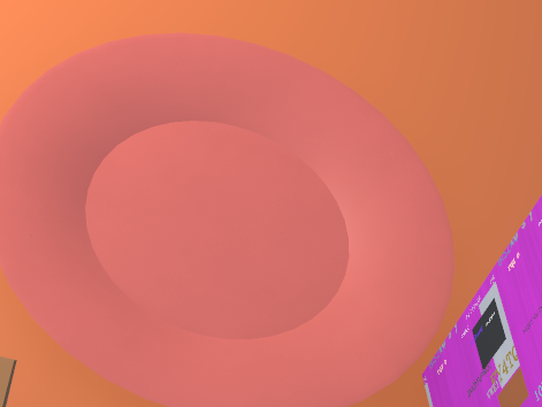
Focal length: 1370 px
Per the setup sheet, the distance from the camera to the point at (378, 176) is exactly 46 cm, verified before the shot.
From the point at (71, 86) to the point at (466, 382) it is 15.9 cm.
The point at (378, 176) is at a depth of 46 cm.
